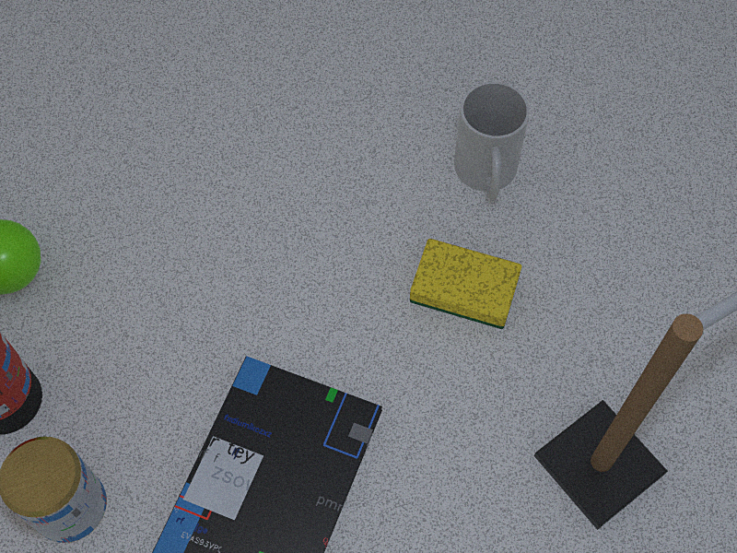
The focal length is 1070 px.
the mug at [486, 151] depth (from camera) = 44.8 in.
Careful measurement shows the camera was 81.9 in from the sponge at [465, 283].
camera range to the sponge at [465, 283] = 81.9 in.
